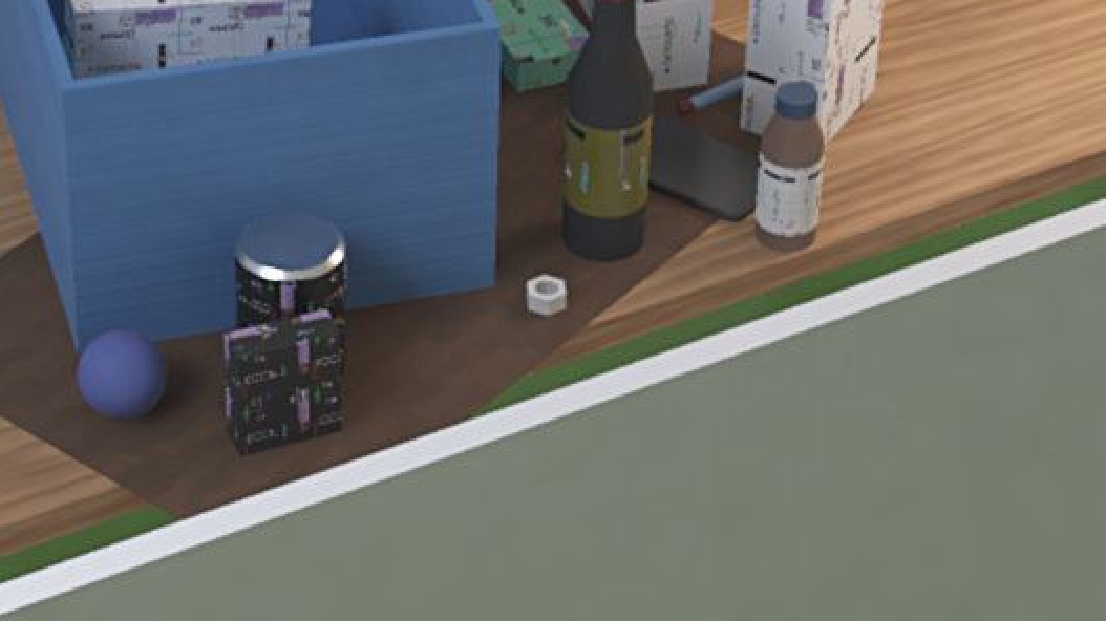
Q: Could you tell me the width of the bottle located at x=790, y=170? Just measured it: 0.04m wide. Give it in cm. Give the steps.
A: True size: about 4.0 cm (your figure)
Answer: 4.0 cm
